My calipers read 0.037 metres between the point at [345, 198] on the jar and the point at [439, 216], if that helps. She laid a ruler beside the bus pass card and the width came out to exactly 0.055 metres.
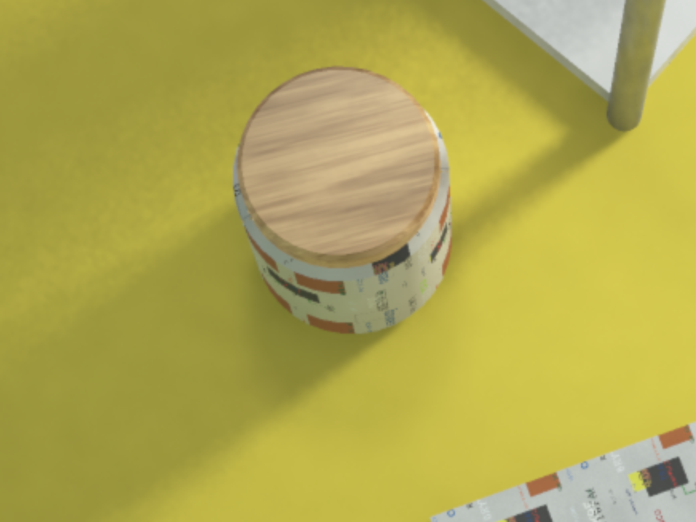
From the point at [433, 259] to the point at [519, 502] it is 0.098 metres.
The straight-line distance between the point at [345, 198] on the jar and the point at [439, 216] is 0.037 metres.
